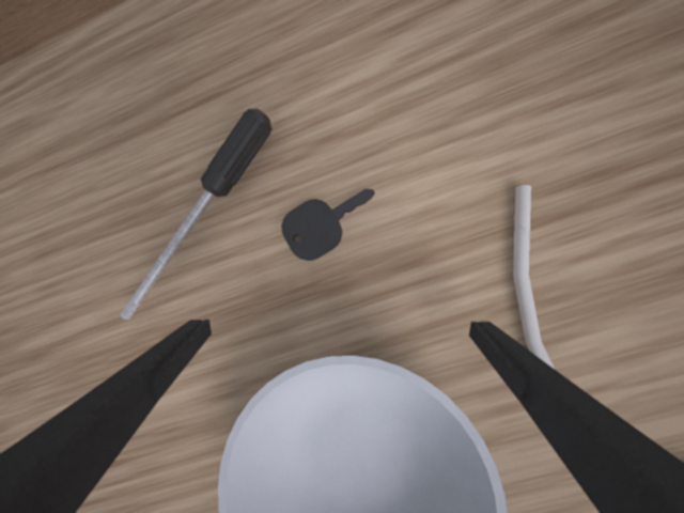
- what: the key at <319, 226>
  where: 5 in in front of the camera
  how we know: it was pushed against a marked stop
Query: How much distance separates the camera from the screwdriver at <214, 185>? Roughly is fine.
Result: 5 in
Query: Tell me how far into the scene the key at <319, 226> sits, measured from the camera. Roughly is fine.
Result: 5 in
